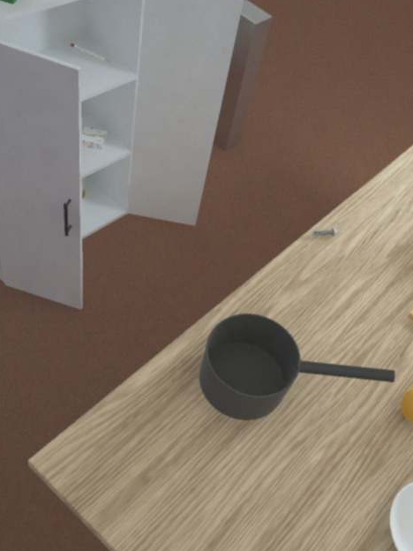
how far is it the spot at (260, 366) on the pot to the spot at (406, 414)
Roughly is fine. Roughly 29 centimetres.
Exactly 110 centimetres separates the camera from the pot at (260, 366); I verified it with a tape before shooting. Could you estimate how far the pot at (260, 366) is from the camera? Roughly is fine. It's 110 centimetres.
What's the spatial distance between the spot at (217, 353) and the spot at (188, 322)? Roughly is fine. I get 103 centimetres.
